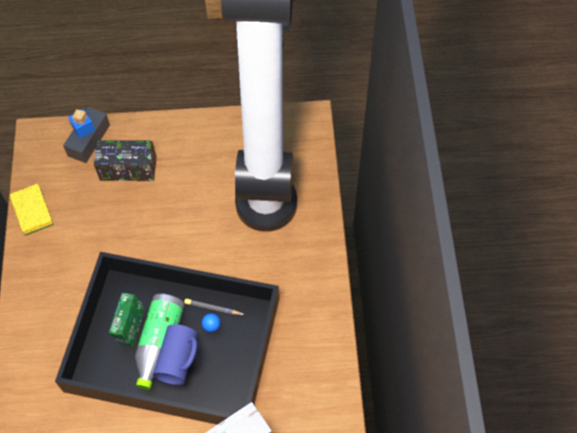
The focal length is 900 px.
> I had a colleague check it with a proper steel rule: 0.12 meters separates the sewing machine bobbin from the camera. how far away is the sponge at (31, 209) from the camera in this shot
About 2.07 meters.
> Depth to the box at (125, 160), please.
About 2.07 meters.
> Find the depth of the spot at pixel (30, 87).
About 3.13 meters.
